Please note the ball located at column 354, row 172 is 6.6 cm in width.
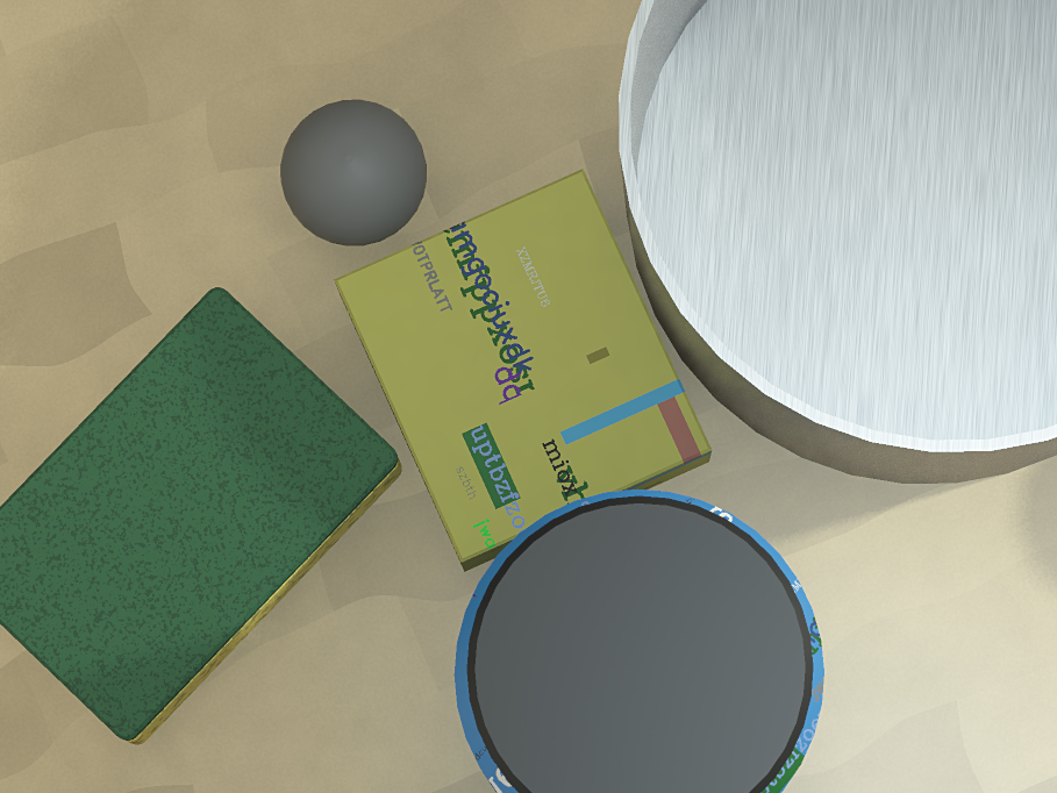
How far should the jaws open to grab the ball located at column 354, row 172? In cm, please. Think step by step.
Real size = 6.6 cm, as given
So the width is 6.6 cm.
